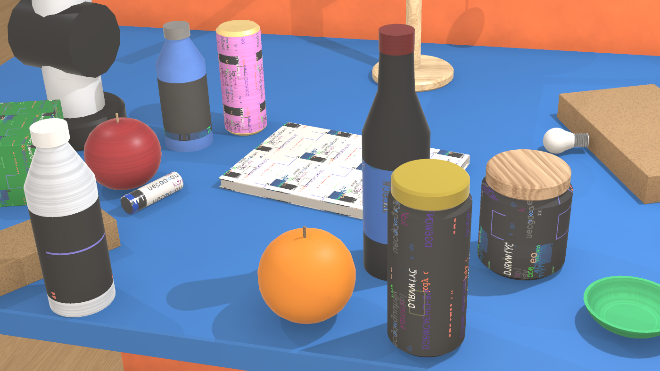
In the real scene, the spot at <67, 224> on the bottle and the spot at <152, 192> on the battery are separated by 21 centimeters, point to point.
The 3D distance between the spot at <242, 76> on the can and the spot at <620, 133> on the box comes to 44.1 centimeters.
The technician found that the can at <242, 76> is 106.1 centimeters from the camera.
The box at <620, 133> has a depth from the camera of 100.1 centimeters.
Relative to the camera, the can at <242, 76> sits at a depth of 106.1 centimeters.
